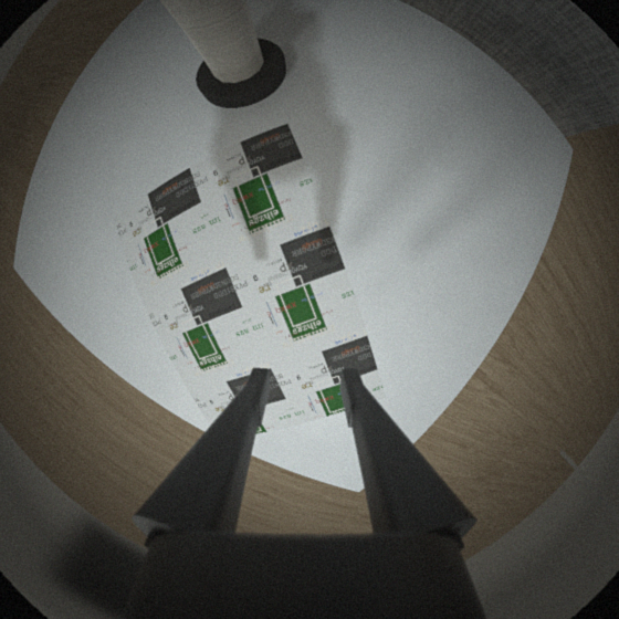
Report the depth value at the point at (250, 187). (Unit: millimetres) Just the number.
204
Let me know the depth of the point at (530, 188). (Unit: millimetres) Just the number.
193
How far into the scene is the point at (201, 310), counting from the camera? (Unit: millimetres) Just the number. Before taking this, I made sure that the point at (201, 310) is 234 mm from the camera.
234
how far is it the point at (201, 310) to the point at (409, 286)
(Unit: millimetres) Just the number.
204
